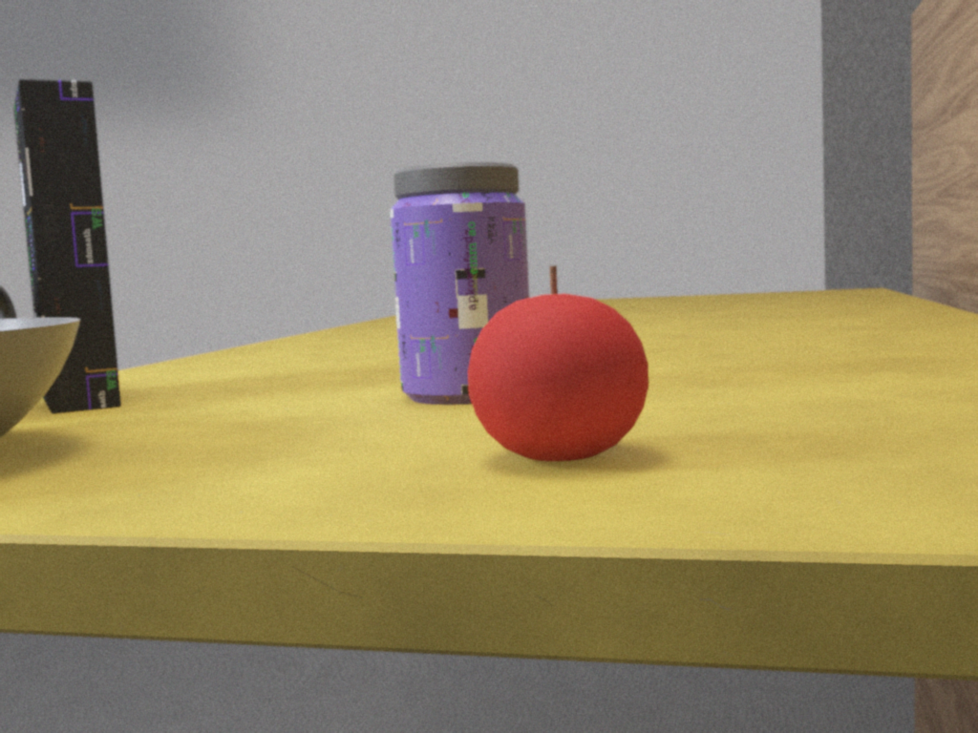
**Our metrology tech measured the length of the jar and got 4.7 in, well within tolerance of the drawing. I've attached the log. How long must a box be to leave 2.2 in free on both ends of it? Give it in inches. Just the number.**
9.1

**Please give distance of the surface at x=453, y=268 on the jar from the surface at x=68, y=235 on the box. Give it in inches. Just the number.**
8.6

